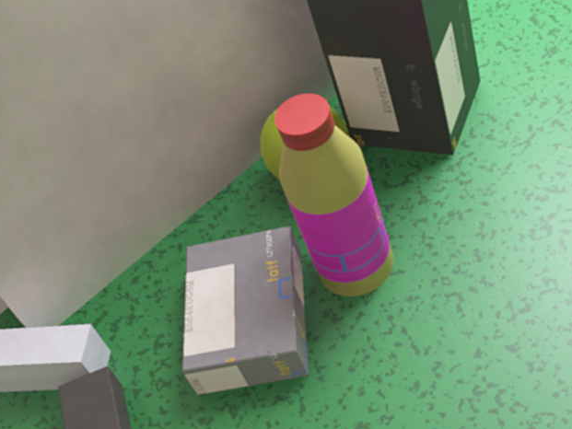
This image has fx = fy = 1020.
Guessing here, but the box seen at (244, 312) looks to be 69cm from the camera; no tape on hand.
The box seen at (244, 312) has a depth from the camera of 60.6cm.
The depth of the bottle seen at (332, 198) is 55.8cm.
